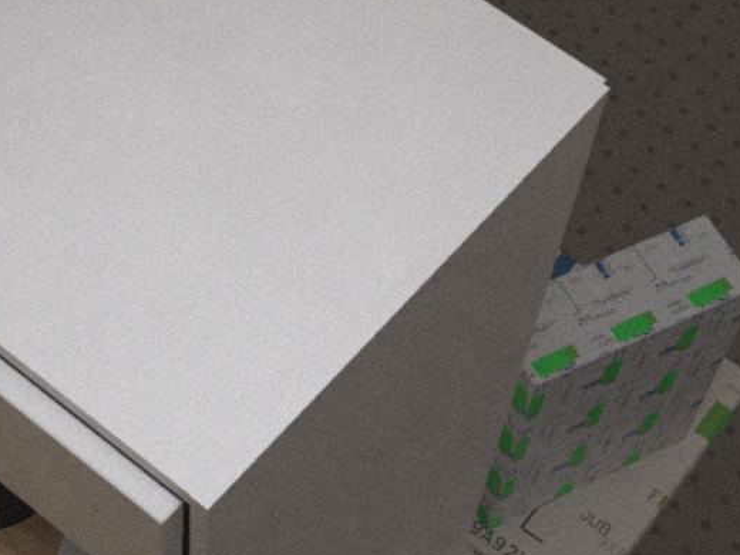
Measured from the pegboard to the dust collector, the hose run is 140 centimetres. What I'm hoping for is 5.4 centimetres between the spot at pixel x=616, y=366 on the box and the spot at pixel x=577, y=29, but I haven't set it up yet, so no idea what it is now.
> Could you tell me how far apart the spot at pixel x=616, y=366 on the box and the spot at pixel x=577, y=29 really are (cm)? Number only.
124.4
